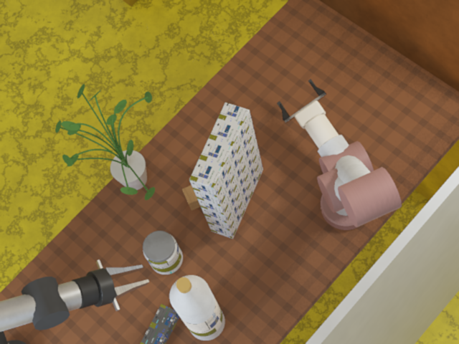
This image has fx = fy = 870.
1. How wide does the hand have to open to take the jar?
around 0.08 metres
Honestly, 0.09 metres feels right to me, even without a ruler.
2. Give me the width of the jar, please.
around 0.08 metres
